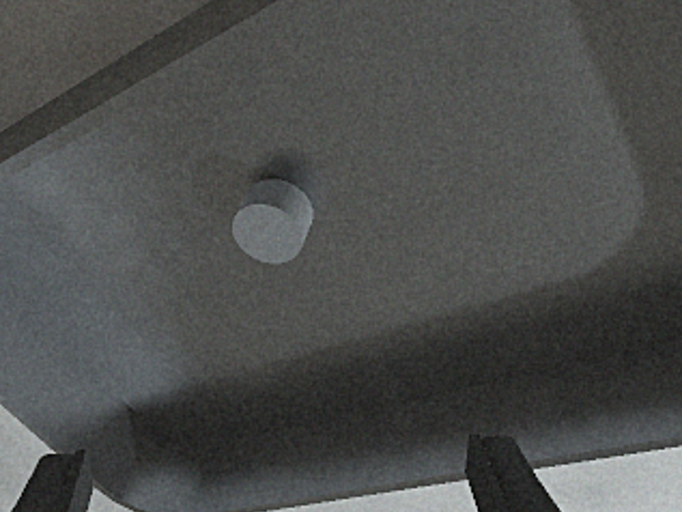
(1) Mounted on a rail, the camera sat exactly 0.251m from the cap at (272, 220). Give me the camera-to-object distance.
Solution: 0.251m
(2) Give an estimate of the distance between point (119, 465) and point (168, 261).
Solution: 0.105m
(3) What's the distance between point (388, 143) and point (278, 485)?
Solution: 0.147m
